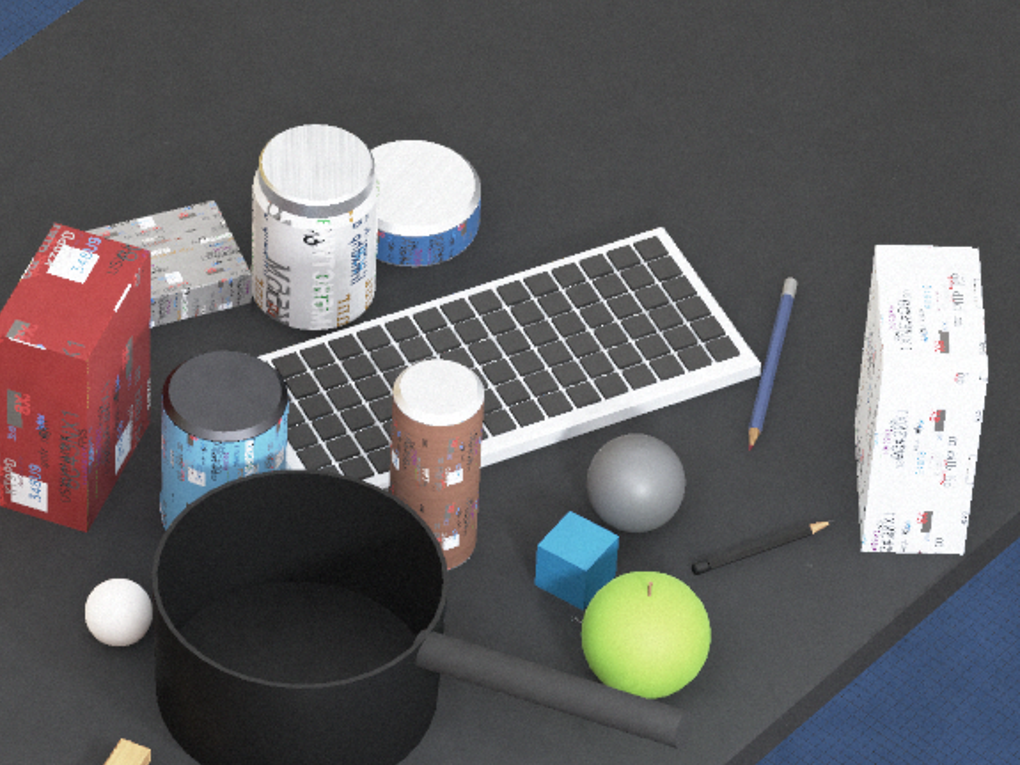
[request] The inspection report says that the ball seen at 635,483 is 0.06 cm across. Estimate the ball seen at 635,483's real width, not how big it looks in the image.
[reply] Roughly 0.06 m. The 0.06 cm figure must have the wrong number or unit.
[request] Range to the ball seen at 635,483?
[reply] 3.89 m
